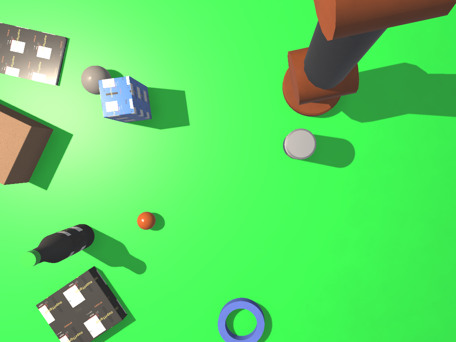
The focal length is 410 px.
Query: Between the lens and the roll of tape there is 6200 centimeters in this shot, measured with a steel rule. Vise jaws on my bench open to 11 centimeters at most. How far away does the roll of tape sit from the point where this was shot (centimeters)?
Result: Roughly 99 centimeters. The 6200 centimeters figure must have the wrong number or unit.
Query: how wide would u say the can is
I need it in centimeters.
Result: about 7 centimeters
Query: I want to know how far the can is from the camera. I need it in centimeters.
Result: about 88 centimeters
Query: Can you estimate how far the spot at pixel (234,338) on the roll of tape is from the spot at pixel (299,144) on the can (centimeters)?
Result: about 49 centimeters
